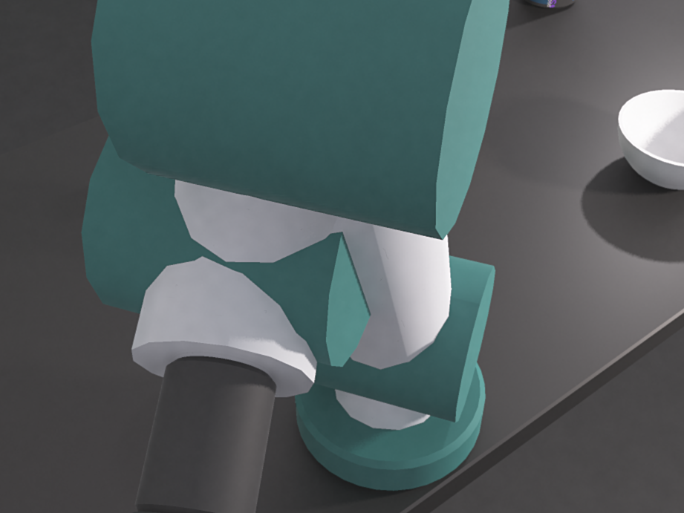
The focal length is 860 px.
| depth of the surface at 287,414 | 64.6 centimetres. |
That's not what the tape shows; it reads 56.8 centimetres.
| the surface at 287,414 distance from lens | 56.8 centimetres. |
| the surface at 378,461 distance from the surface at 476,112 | 29.3 centimetres. |
